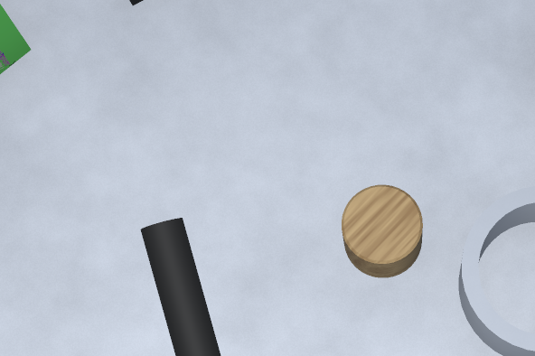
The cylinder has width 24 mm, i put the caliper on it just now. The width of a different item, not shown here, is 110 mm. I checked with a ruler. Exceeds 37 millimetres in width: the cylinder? no
